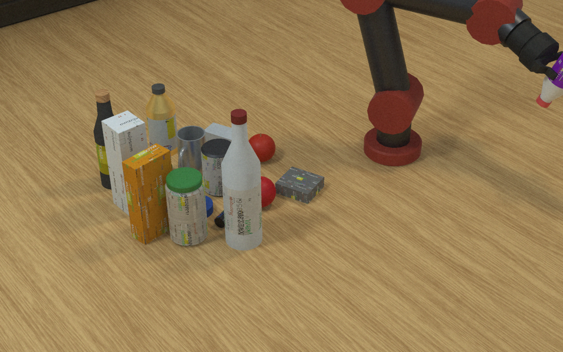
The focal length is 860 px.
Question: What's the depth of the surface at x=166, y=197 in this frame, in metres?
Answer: Roughly 1.71 m

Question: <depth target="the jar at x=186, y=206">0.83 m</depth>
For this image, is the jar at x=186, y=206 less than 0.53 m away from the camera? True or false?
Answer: False

